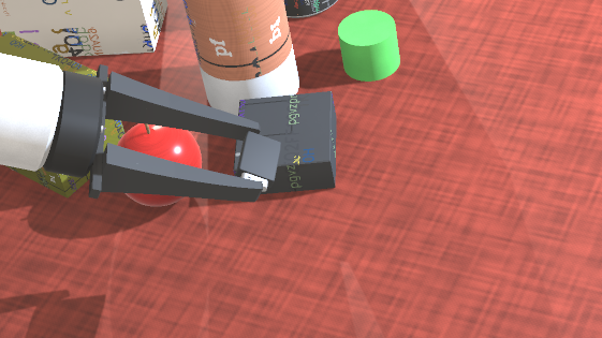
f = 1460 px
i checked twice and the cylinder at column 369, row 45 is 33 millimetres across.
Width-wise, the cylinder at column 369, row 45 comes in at 33 millimetres.
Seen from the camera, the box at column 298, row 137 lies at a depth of 812 millimetres.
